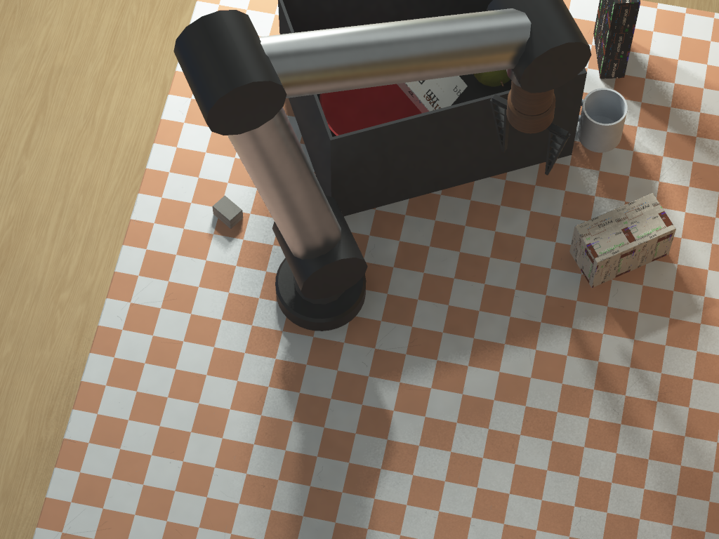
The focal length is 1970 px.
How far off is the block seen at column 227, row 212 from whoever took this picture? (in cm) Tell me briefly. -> Maybe 290 cm.
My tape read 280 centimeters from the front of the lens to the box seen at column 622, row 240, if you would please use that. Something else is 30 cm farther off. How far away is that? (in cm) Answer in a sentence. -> Going by the figure you gave, it's 310 cm.
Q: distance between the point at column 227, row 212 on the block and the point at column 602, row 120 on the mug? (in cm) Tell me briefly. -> 59 cm
